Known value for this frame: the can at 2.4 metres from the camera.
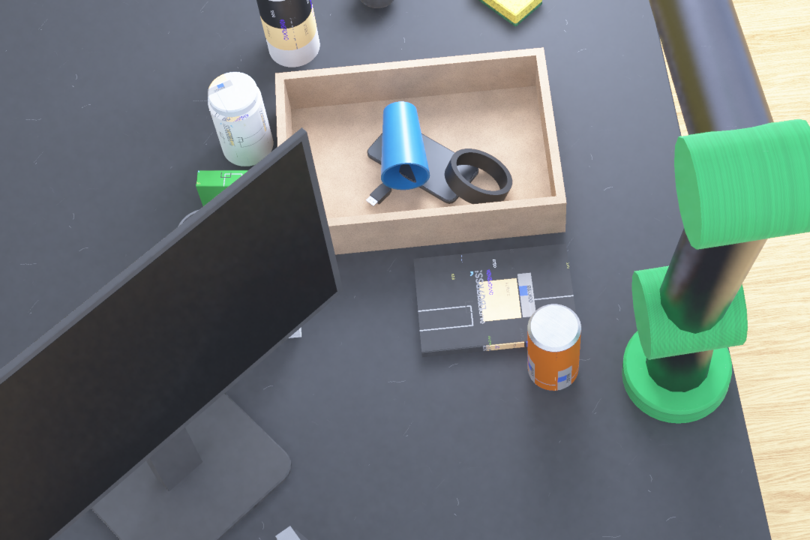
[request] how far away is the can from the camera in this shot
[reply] 2.4 metres
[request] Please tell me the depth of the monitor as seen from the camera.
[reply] 2.18 metres
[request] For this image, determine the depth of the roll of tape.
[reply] 2.74 metres
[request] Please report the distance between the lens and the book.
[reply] 2.61 metres
